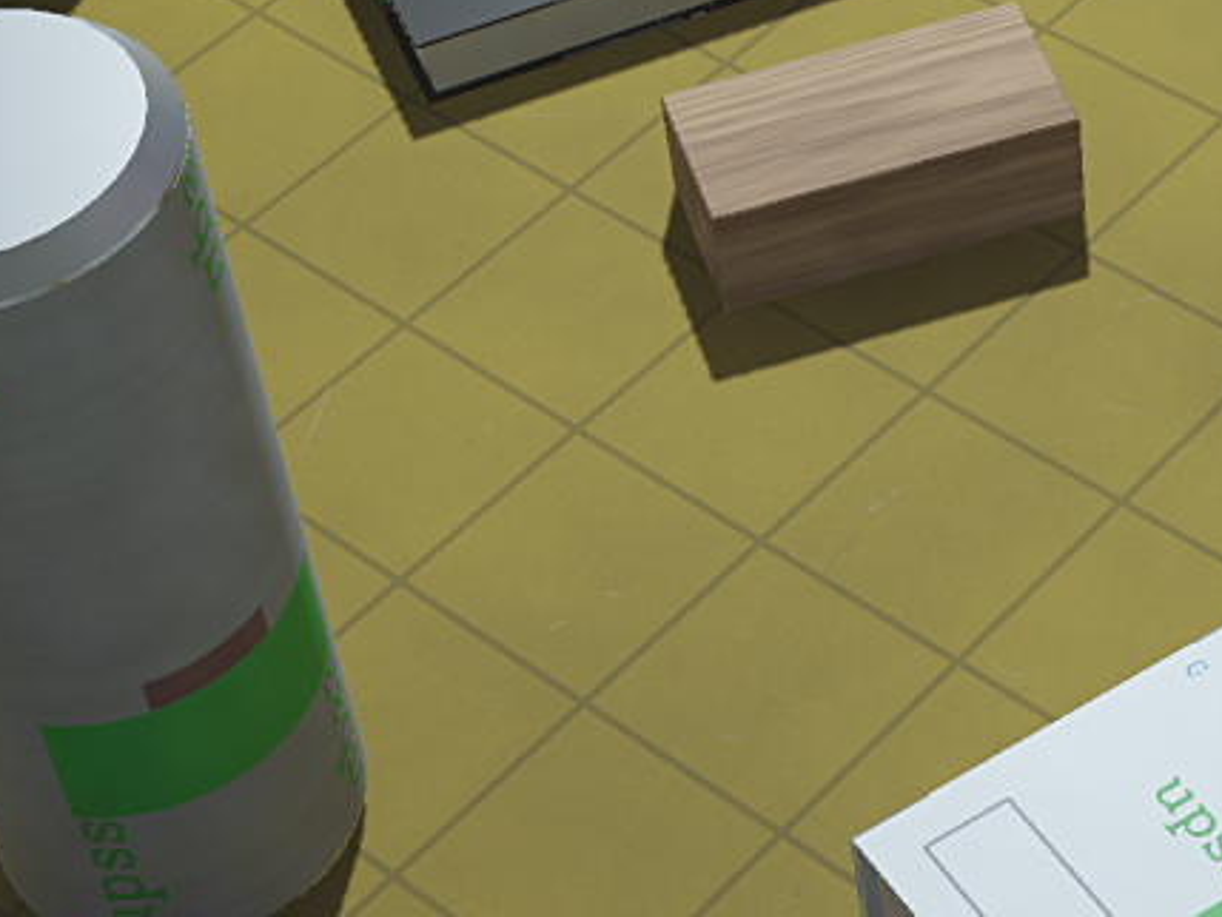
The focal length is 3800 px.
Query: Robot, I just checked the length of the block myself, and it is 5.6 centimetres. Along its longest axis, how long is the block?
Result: It's 5.6 centimetres long.
